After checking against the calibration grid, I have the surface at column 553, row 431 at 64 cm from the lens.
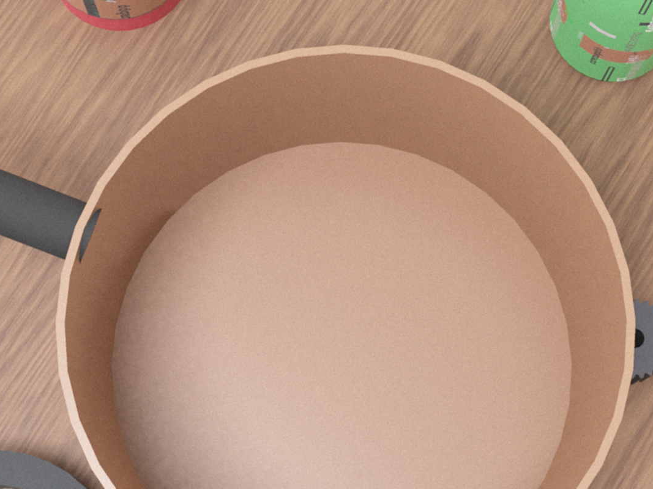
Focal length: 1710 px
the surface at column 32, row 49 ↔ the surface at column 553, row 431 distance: 25.2 cm
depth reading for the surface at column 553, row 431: 64 cm
